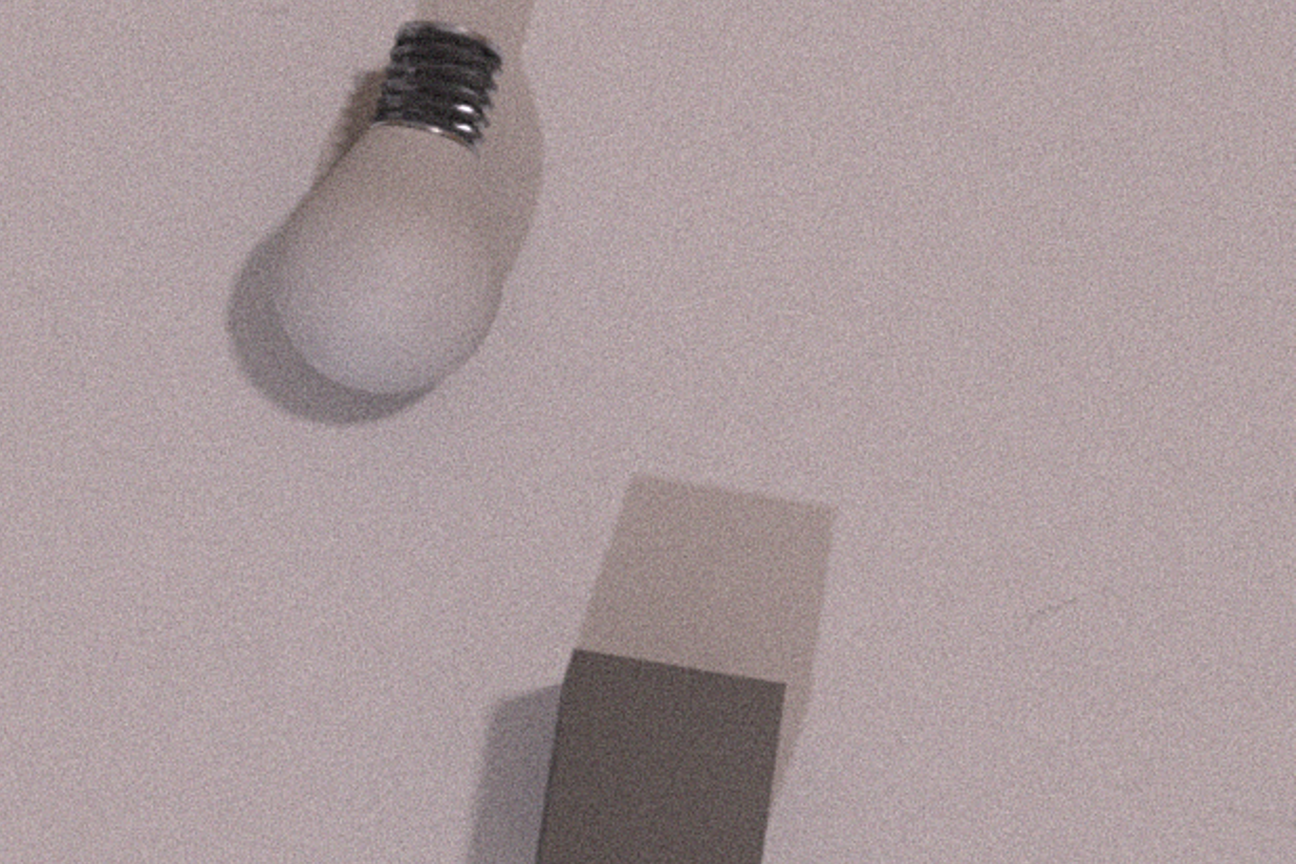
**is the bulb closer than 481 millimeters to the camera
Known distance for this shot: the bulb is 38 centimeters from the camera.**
yes

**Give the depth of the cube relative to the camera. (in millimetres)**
366 millimeters

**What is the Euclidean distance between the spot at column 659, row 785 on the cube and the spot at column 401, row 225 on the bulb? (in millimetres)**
63 millimeters

